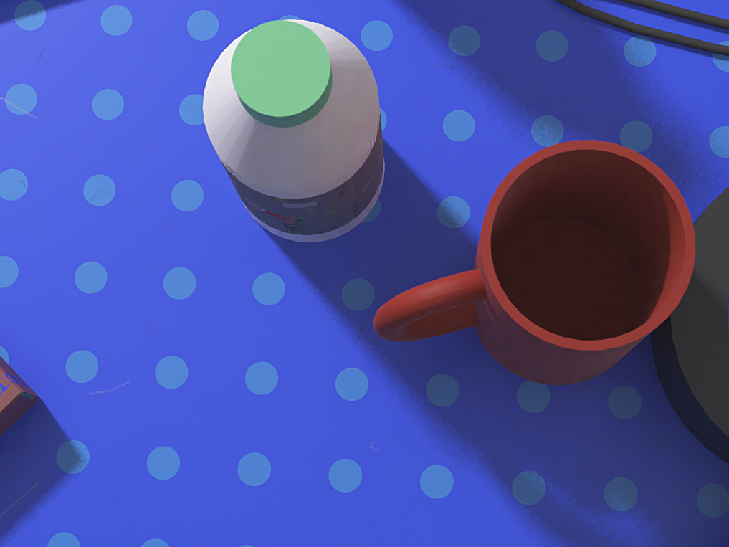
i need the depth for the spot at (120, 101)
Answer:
about 614 millimeters
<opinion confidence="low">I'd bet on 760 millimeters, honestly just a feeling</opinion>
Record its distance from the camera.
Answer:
about 614 millimeters
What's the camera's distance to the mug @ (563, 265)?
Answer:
about 594 millimeters
